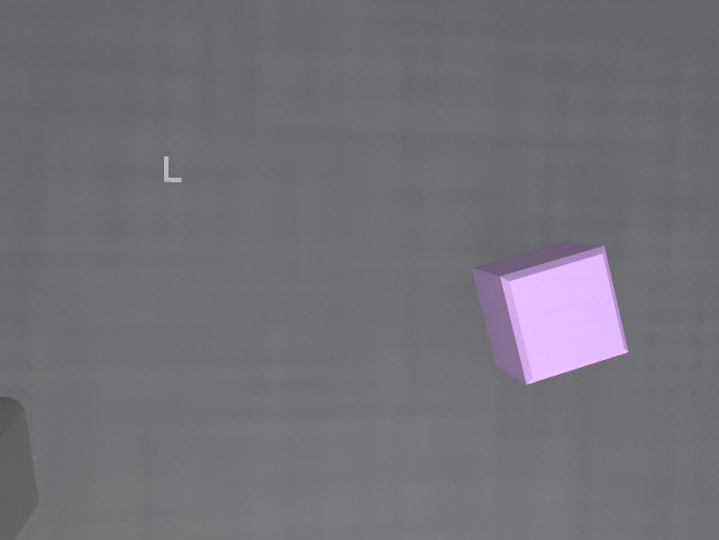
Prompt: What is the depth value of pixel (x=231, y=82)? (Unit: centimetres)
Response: 13.9

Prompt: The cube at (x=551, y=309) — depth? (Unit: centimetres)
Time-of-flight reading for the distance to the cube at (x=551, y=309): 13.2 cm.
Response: 13.2

